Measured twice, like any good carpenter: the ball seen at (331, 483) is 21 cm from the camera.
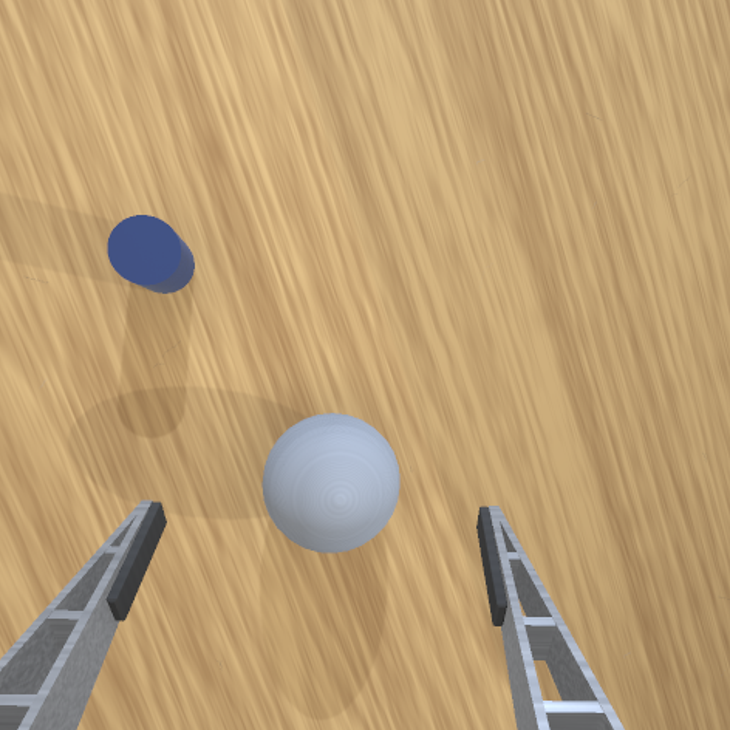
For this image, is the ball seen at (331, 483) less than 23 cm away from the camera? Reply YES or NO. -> YES
